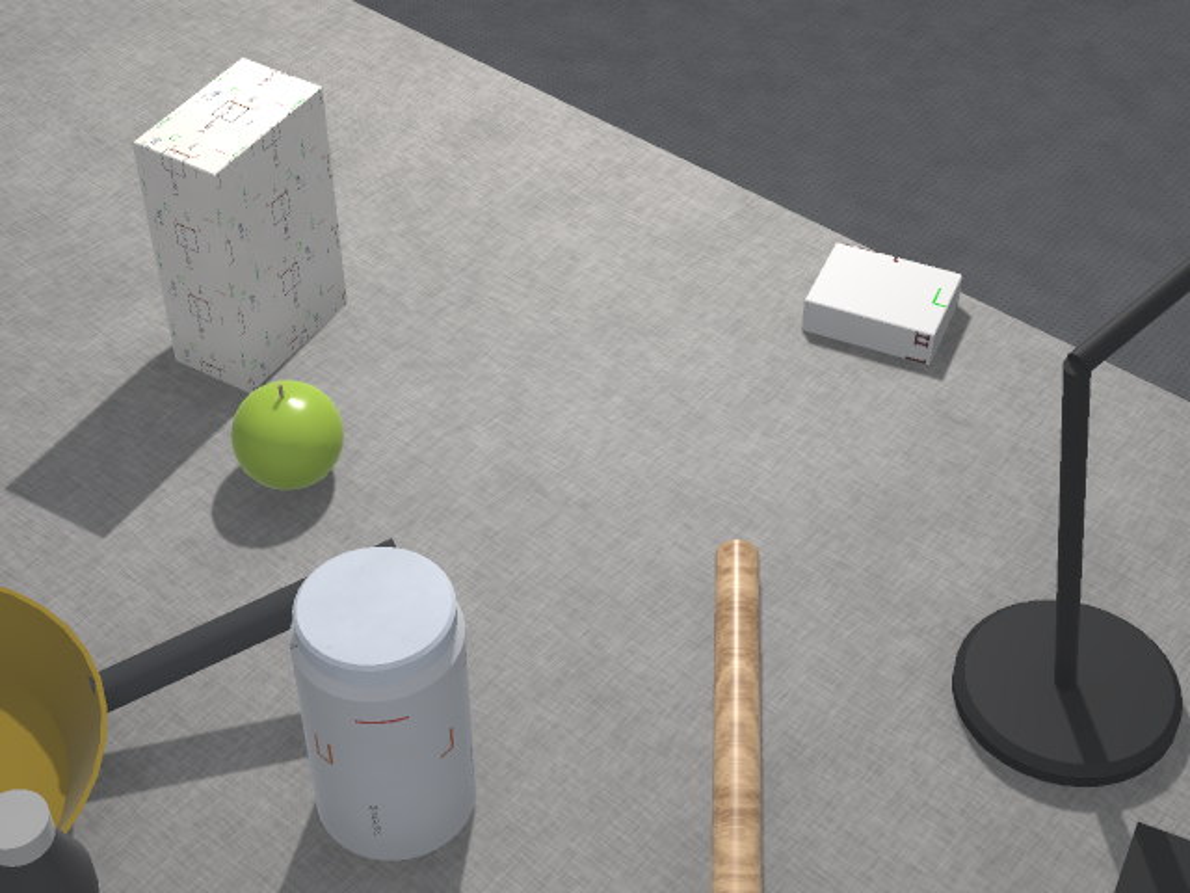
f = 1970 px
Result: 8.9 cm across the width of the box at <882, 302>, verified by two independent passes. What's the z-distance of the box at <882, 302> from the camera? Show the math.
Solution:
Physical span = 8.9 cm (as stated)
Endpoints: (815, 283), (949, 321)
Span in pixels = sqrt((949 - 815)^2 + (321 - 283)^2) = 139 px
Distance = focal length * physical span / span in pixels = 1970 * 8.9 / 139 = 126.1 cm
